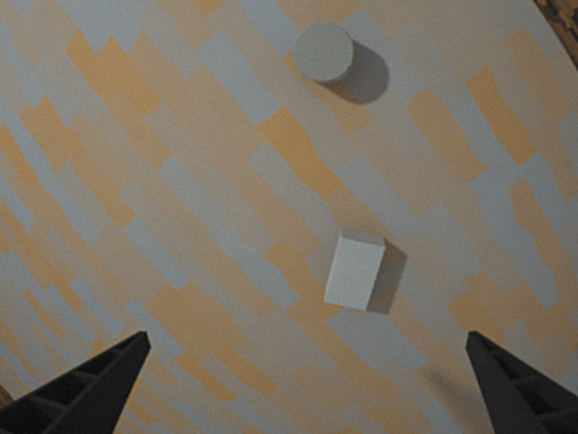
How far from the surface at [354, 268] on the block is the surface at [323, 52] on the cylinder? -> The direct distance between the surface at [323, 52] on the cylinder and the surface at [354, 268] on the block works out to 12.1 centimeters.
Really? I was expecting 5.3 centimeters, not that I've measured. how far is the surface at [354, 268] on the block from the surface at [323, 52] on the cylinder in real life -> Between the surface at [323, 52] on the cylinder and the surface at [354, 268] on the block, the distance is 12.1 centimeters.
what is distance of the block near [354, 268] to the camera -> The distance from the camera to the block near [354, 268] is 21.3 centimeters.
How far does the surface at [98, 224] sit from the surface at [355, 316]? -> The straight-line distance between the surface at [355, 316] and the surface at [98, 224] is 19.5 centimeters.
